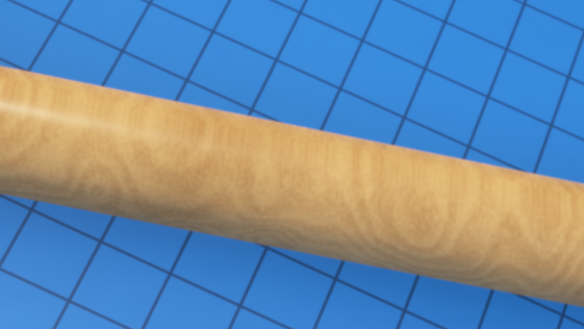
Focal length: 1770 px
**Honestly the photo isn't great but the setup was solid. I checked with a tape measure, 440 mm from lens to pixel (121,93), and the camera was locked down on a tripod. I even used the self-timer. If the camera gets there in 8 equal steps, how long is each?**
55 mm

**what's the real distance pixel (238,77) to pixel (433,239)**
80 mm

